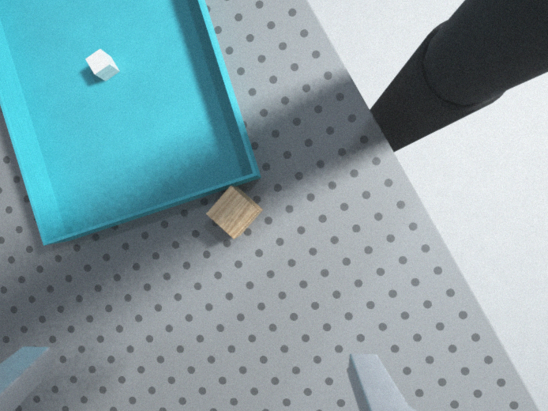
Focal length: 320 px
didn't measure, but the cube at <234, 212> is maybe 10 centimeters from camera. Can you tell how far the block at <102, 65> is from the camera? 32.7 centimeters.
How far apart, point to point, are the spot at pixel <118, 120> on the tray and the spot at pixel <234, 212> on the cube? 16.9 centimeters.
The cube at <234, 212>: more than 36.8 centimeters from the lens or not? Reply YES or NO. NO.
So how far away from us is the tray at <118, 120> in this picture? 34.7 centimeters.
